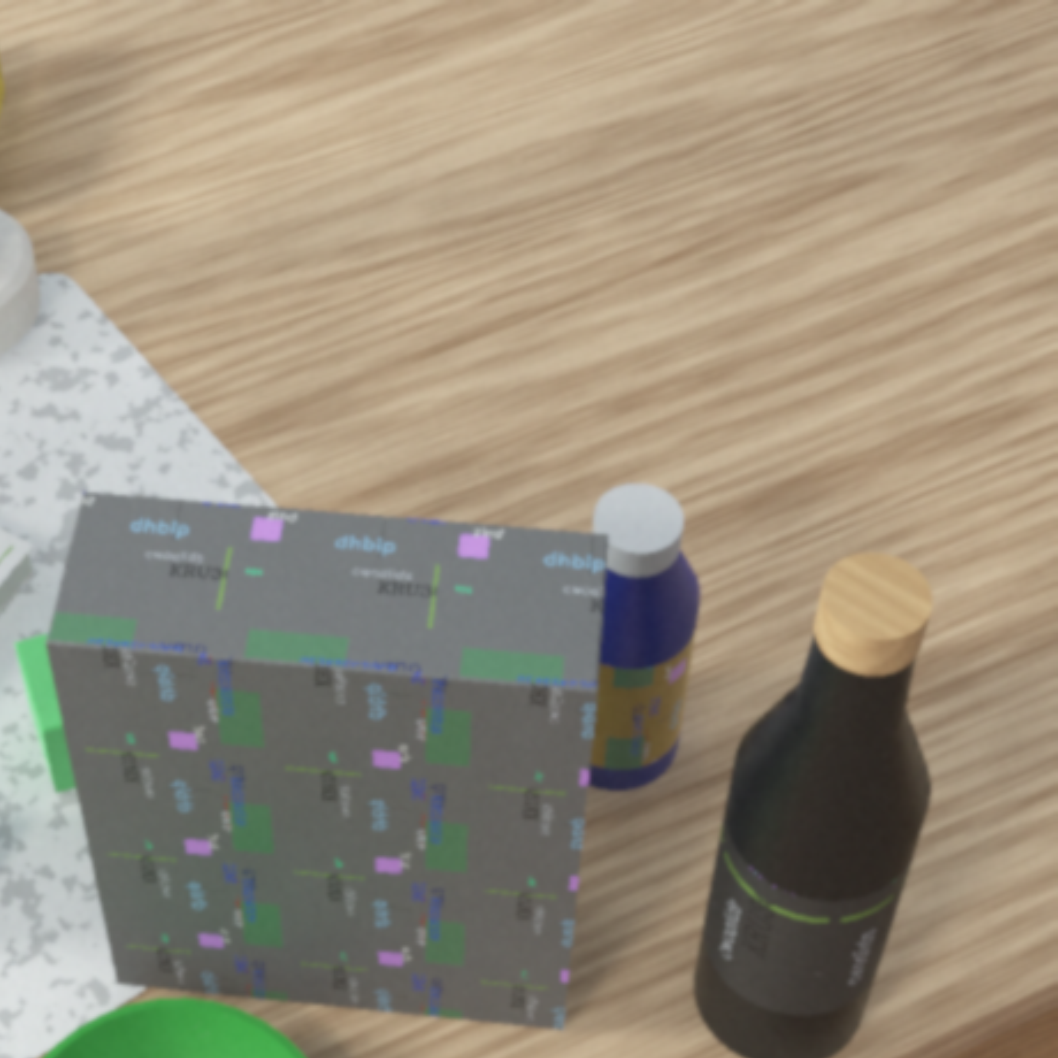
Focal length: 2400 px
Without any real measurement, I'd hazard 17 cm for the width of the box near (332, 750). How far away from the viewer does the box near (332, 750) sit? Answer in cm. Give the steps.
Physical size ≈ 15.7 cm
Opposite edges: (65, 730), (587, 782)
Apparent size = √((587 - 65)² + (782 - 730)²) = 525 px
Depth = focal length · physical size / apparent size = 2400 · 15.7 / 525 = 71.8 cm
